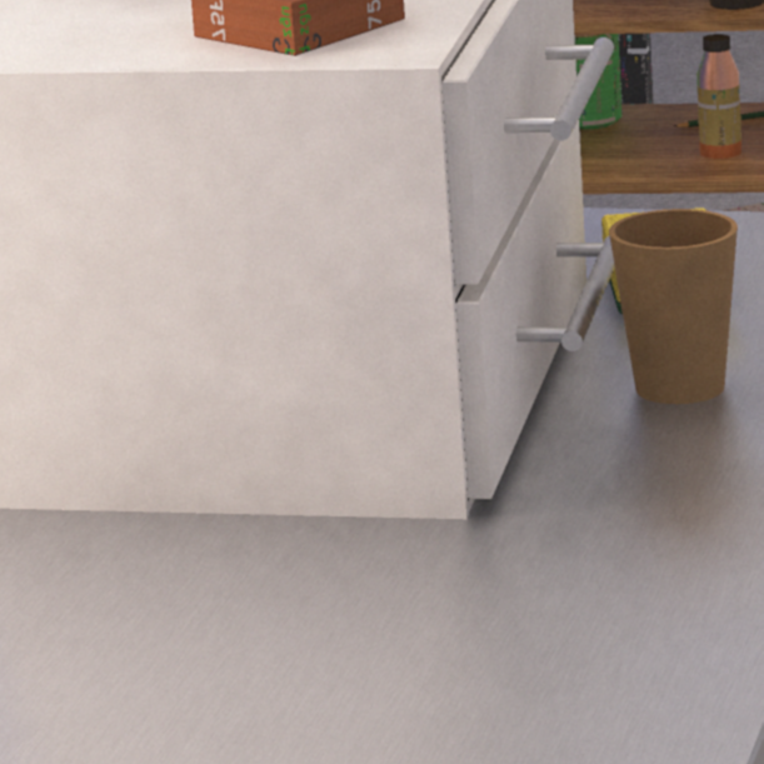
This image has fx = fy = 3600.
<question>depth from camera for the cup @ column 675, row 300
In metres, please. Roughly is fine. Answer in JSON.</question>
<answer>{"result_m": 1.9}</answer>
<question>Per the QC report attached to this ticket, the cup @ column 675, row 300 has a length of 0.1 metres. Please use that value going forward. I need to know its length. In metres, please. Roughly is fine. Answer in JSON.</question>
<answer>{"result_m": 0.1}</answer>
